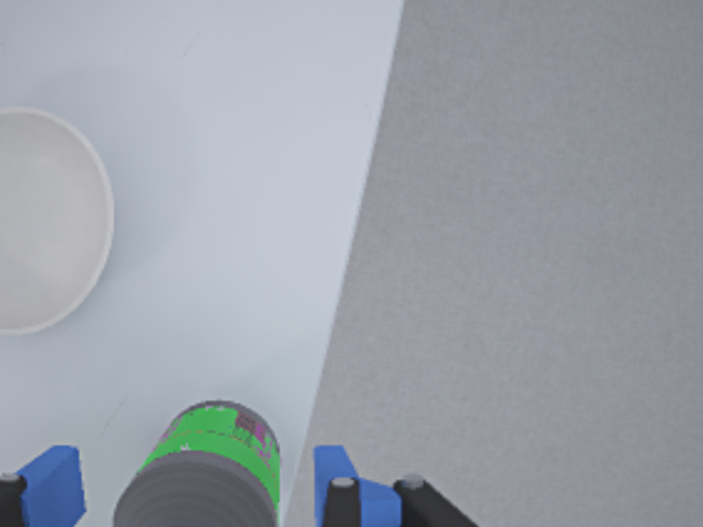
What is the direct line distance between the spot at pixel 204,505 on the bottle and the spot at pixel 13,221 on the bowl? As the crow flies, the spot at pixel 204,505 on the bottle to the spot at pixel 13,221 on the bowl is 19.8 cm.
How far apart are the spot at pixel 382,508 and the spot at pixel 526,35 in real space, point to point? The straight-line distance between the spot at pixel 382,508 and the spot at pixel 526,35 is 109.7 cm.
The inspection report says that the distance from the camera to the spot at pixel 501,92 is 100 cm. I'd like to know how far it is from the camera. The camera is separated from the spot at pixel 501,92 by 100 cm.
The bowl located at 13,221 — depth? The range from the camera to the bowl located at 13,221 is 28.1 cm.
